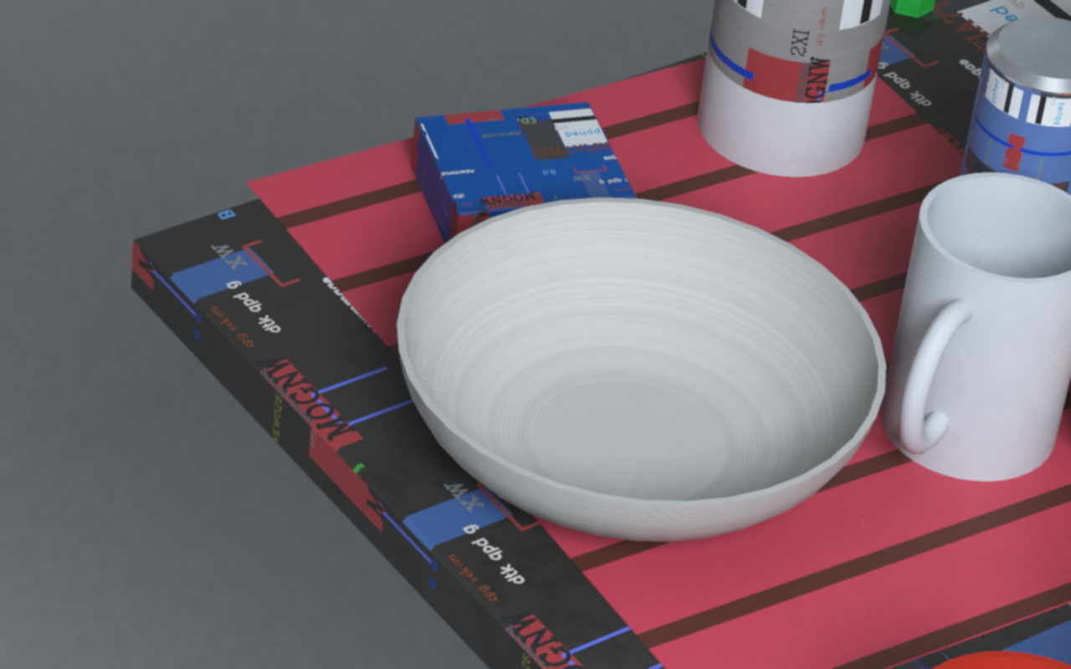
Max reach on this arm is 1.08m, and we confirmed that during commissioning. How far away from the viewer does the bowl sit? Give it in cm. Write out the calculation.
Physical span ~ 19.0 cm
Endpoints: (398, 335), (879, 404)
Span in pixels = sqrt((879 - 398)**2 + (404 - 335)**2) = 486 px
Focal length ~ 3960 px
Depth = focal length * physical span / span in pixels = 3960 * 19.0 / 486 = 154.8 cm
